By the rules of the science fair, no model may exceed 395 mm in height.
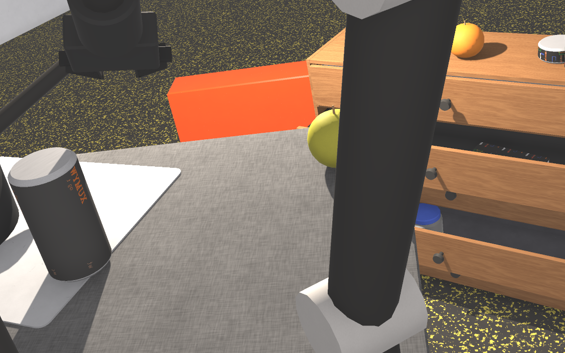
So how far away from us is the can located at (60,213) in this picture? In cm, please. 65.8
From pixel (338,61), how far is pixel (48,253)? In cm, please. 119.9
